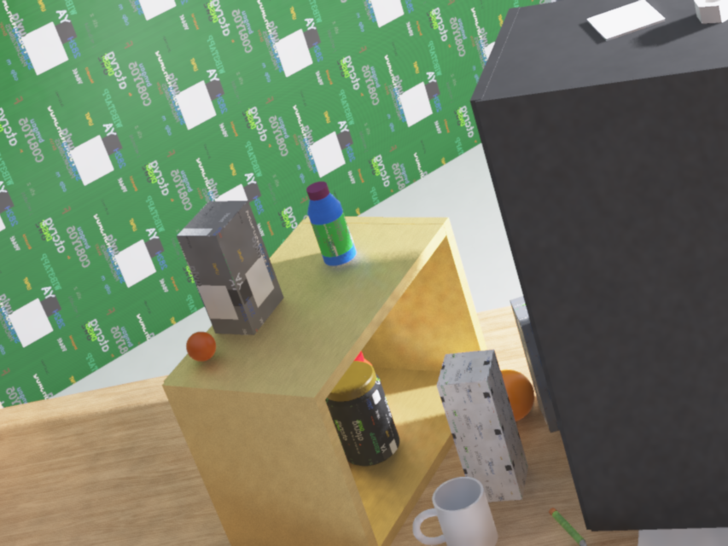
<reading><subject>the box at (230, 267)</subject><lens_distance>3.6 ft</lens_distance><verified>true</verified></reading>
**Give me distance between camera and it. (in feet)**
It's 3.6 ft away.

